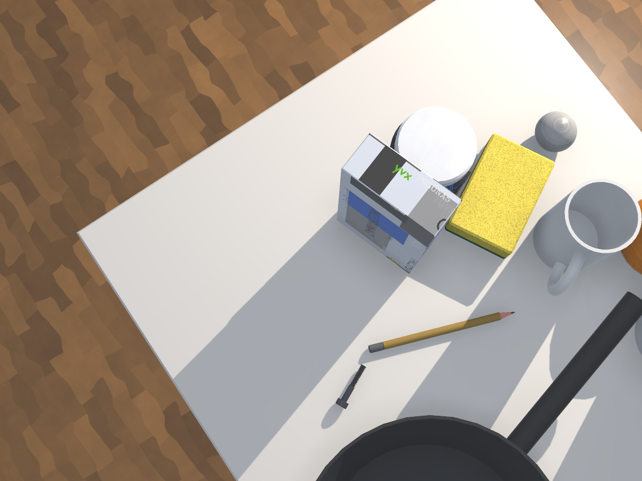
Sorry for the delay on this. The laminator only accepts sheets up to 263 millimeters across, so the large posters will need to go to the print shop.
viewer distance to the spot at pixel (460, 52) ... 805 millimeters
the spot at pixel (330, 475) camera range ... 687 millimeters
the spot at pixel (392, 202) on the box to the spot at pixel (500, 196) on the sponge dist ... 191 millimeters
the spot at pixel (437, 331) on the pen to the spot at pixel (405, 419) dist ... 96 millimeters
